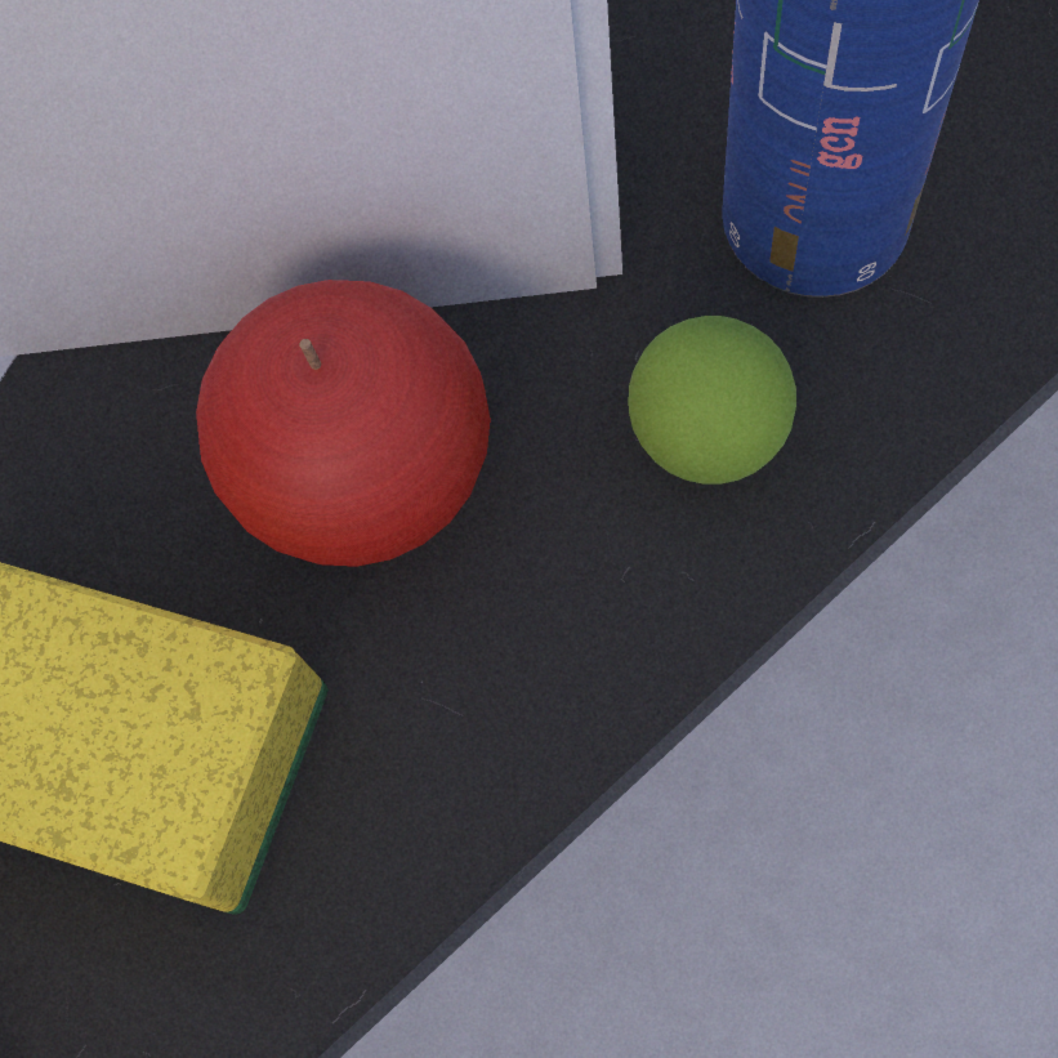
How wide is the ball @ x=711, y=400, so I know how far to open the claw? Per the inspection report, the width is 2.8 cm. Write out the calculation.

Physical span: about 2.8 cm (given)
No estimate is needed, so the answer is 2.8 cm.
